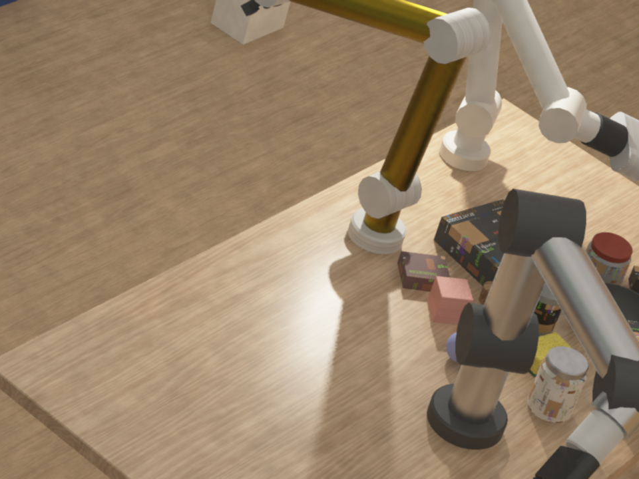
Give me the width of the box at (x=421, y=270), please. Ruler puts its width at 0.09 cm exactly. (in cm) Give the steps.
0.09 cm can't be right, so I'll go by the picture.
Distance ≈ 400.2 cm
Opposite edges: (398, 269), (449, 275)
Size in the image = √((449 - 398)² + (275 - 269)²) = 51 px
Focal length ≈ 2190 px
Actual size = distance · size in the image / focal length = 400.2 · 51 / 2190 = 9.3 cm
